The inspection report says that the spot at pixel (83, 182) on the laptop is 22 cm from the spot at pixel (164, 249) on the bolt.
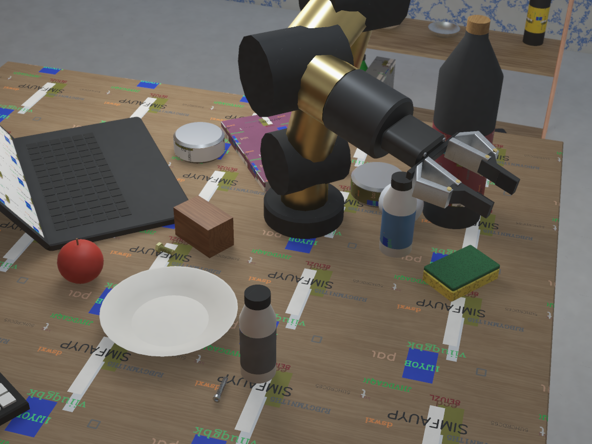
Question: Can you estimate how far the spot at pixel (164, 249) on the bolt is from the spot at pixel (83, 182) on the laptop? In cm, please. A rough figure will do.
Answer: 22

